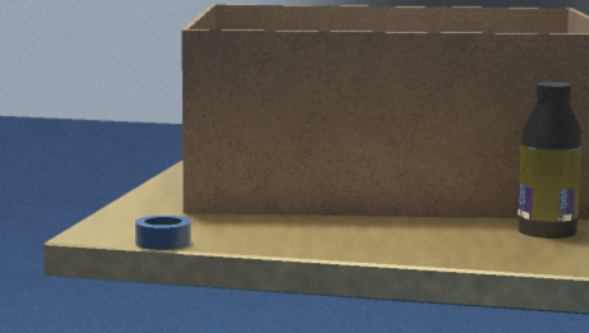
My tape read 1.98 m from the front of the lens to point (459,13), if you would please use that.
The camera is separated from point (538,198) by 1.55 m.
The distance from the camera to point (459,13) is 1.98 m.
